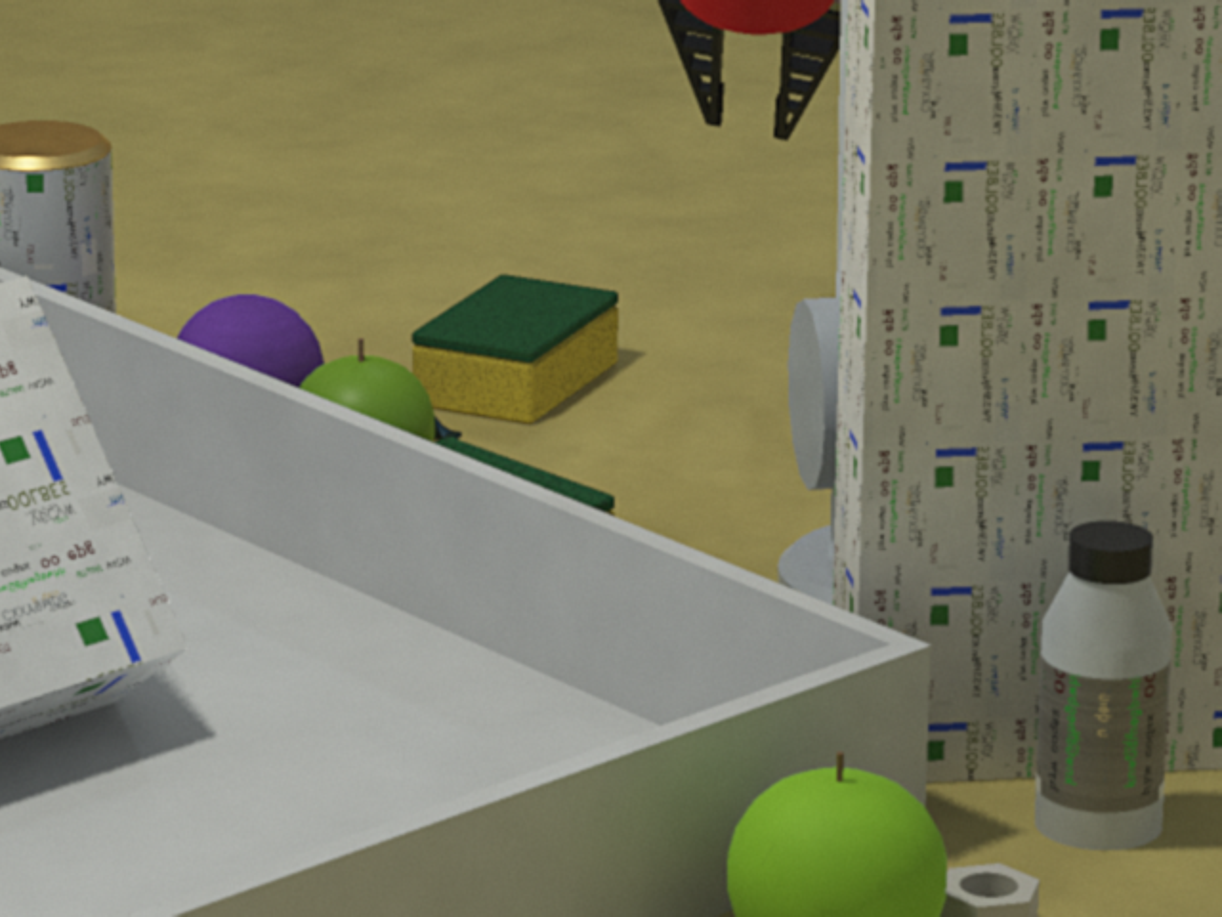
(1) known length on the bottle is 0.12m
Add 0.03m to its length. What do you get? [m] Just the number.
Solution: 0.15
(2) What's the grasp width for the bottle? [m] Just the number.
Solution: 0.05
